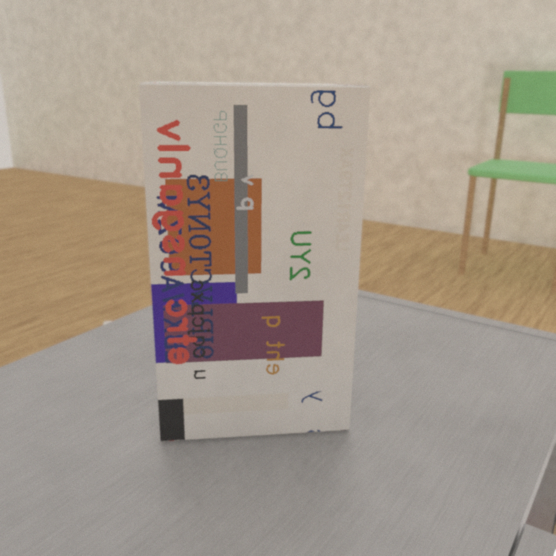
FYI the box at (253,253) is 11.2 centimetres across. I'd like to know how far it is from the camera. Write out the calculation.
Actual size ≈ 11.2 cm (your figure)
Edge pixels: (149, 261), (360, 249)
Size in pixels = √((360 − 149)² + (261 − 249)²) = 211 px
Focal length ≈ 580 px
Distance from the camera = focal length × actual size ÷ size in pixels = 580 × 11.2 ÷ 211 = 30.8 cm
